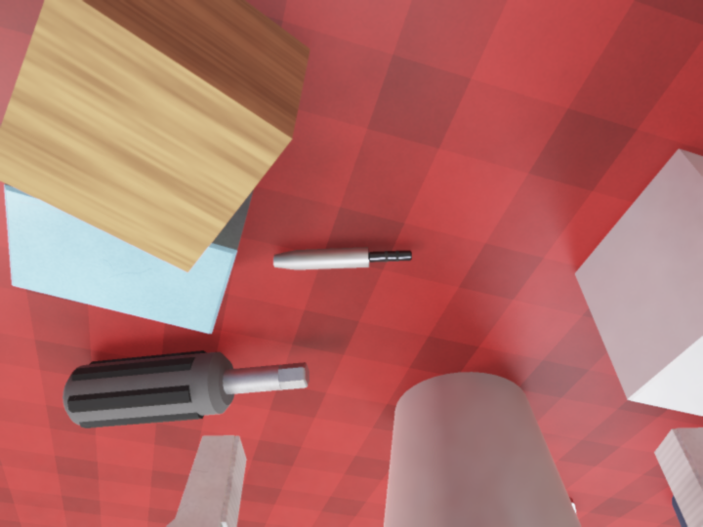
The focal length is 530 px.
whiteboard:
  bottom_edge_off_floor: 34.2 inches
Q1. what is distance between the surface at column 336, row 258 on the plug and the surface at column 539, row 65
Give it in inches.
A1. 3.1 inches.

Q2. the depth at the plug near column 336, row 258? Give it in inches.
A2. 6.7 inches.

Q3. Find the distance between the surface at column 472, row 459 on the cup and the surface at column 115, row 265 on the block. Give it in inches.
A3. 5.2 inches.

